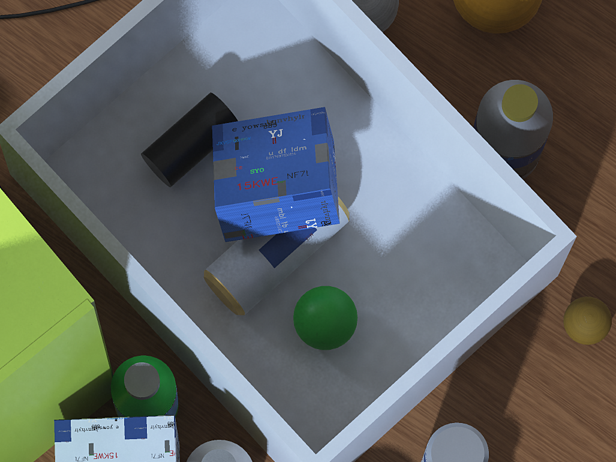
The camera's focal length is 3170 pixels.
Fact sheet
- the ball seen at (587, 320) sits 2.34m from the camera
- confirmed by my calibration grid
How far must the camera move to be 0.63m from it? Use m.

1.71

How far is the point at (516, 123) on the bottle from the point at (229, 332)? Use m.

0.27

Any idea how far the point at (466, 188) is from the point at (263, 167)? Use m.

0.16

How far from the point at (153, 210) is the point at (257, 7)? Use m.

0.18

